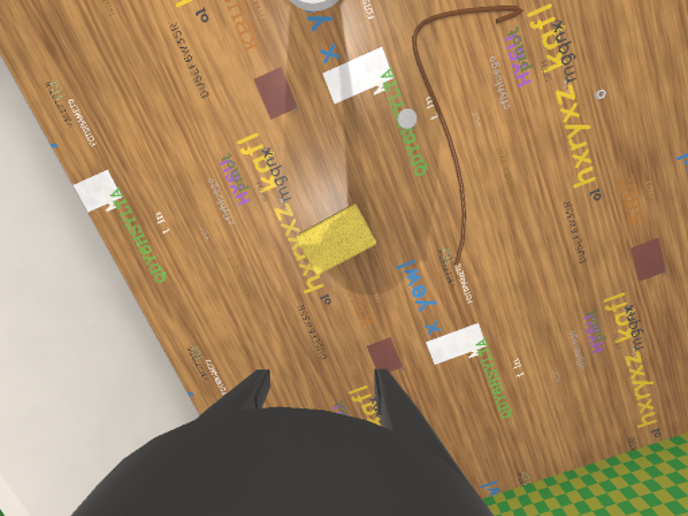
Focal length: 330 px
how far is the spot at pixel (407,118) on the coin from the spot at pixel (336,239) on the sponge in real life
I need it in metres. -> 0.179 m
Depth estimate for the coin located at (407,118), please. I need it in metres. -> 0.417 m
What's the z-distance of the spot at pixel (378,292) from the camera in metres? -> 0.464 m
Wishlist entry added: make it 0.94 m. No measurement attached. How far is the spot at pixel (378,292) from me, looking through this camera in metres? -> 0.464 m
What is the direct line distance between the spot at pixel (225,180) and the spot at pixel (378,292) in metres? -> 0.257 m
